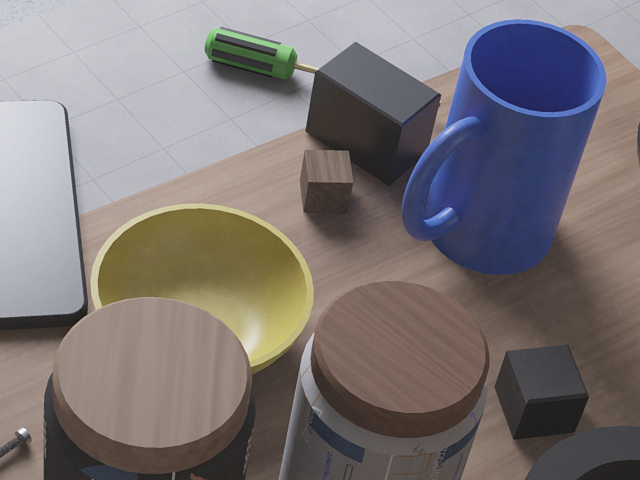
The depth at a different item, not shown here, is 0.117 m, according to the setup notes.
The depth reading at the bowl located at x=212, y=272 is 0.764 m.
